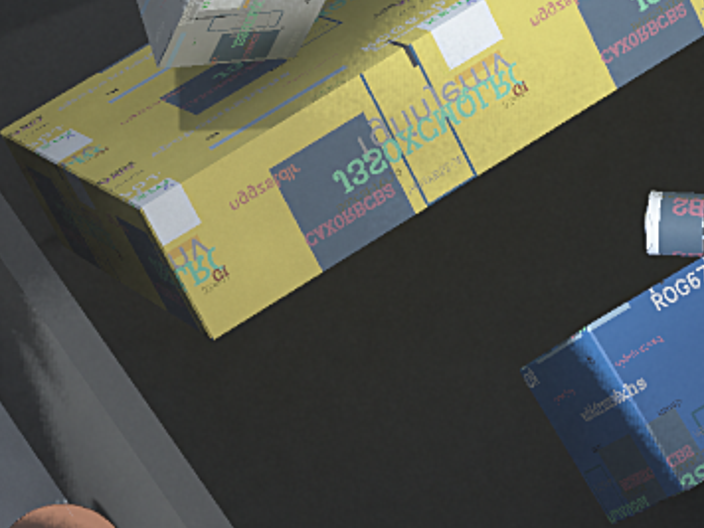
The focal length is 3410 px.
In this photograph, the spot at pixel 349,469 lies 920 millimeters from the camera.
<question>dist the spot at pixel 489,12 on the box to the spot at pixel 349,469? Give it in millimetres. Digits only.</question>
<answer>151</answer>
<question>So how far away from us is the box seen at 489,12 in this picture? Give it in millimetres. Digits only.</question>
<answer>831</answer>
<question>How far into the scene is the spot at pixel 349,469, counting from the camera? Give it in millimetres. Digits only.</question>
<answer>920</answer>
